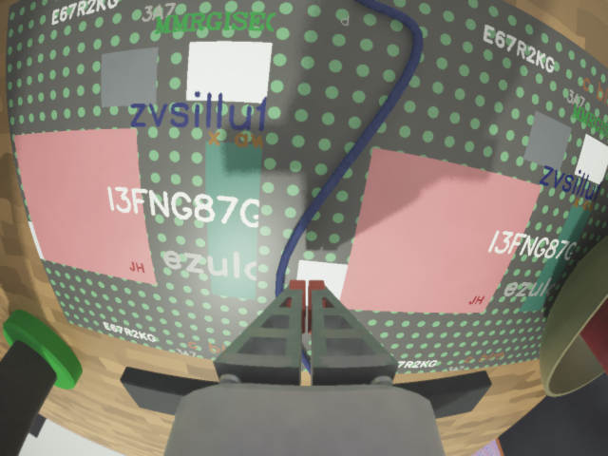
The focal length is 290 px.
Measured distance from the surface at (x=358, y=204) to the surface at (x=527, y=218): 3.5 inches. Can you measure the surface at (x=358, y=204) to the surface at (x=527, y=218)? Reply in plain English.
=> A straight line from the surface at (x=358, y=204) to the surface at (x=527, y=218) would be 3.5 inches long.
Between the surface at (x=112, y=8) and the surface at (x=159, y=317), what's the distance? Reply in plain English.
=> From the surface at (x=112, y=8) to the surface at (x=159, y=317) it is 6.2 inches.
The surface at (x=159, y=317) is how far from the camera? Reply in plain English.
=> The surface at (x=159, y=317) sits 5.9 inches from the camera.
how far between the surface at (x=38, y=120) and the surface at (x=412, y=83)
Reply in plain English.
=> As the crow flies, the surface at (x=38, y=120) to the surface at (x=412, y=83) is 6.7 inches.
